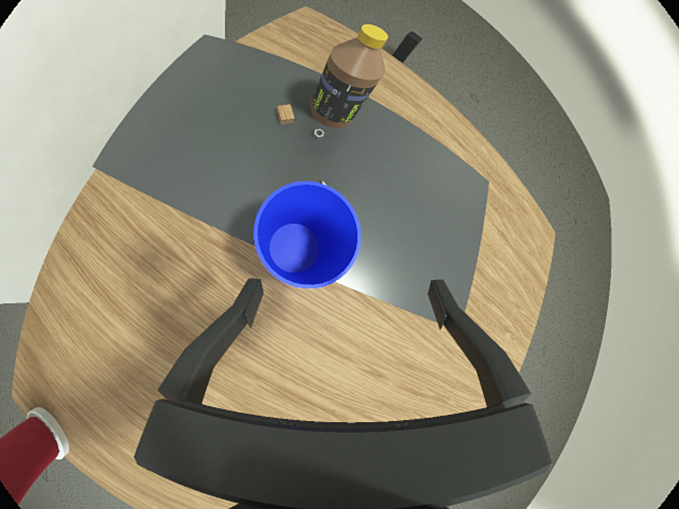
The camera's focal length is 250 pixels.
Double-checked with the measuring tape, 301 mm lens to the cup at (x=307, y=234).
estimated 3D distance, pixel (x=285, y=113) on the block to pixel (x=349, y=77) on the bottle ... 109 mm
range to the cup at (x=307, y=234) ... 301 mm
